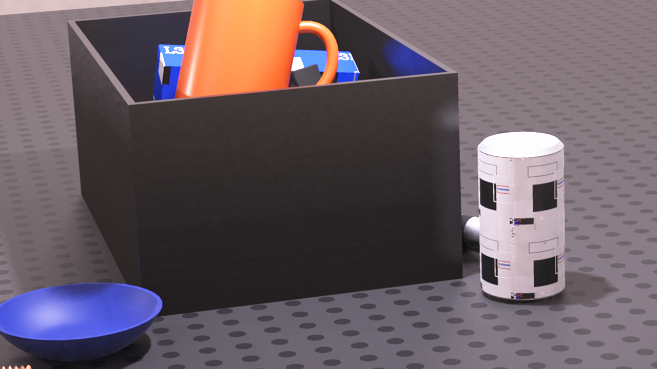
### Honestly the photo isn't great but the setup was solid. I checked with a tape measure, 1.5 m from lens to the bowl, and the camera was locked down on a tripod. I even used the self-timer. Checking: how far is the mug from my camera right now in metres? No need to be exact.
1.6 m

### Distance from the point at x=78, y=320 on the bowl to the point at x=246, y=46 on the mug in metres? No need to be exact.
0.3 m

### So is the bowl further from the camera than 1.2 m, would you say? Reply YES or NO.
YES

